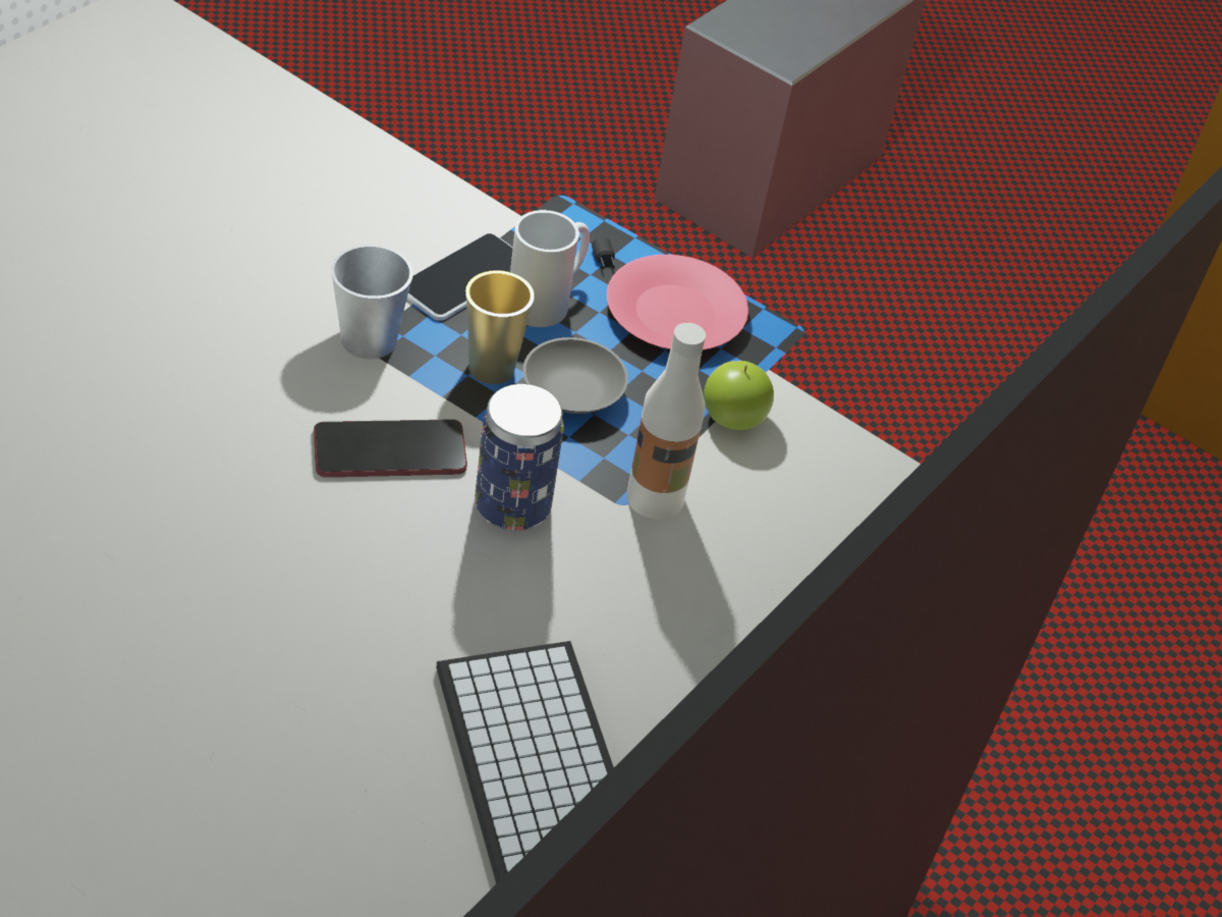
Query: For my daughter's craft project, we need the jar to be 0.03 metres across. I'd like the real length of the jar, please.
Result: 0.15 metres
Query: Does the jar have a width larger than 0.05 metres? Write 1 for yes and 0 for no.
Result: 1
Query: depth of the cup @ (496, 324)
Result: 1.94 metres
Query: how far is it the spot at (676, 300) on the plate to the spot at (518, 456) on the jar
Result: 0.43 metres
